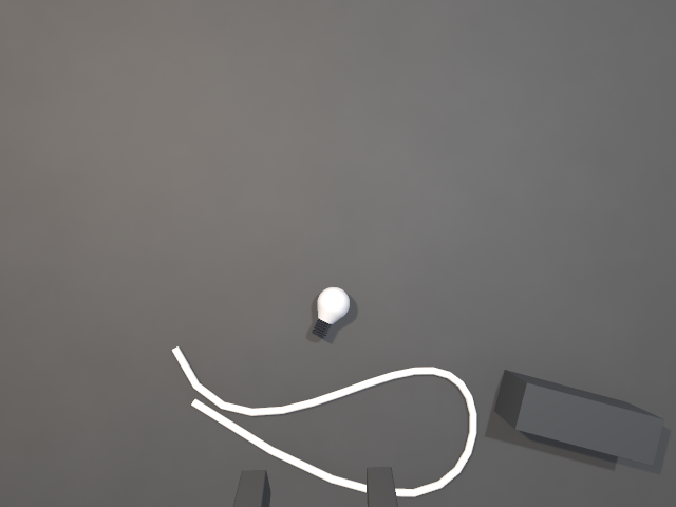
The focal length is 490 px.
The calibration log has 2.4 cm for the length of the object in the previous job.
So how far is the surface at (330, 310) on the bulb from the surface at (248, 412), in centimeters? ~11.9 cm
